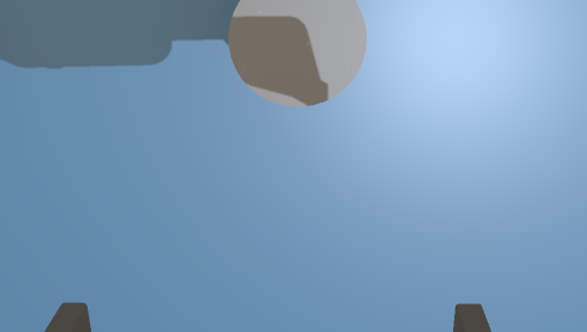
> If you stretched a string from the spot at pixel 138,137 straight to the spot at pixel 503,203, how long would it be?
14.2 cm
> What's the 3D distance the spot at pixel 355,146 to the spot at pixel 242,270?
6.9 cm
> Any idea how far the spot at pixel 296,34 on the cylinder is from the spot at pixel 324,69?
1.4 cm
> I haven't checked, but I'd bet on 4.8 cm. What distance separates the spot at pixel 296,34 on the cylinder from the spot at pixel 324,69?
1.4 cm
